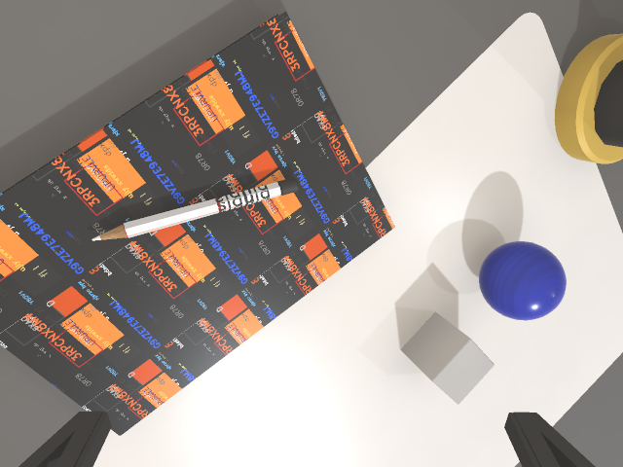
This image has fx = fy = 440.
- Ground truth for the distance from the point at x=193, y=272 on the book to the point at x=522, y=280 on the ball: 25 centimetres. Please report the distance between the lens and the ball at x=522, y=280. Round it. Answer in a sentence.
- The depth is 34 centimetres.
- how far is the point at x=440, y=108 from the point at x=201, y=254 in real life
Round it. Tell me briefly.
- 20 centimetres
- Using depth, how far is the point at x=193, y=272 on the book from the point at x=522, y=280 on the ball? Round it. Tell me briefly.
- Based on your figure, 25 centimetres.
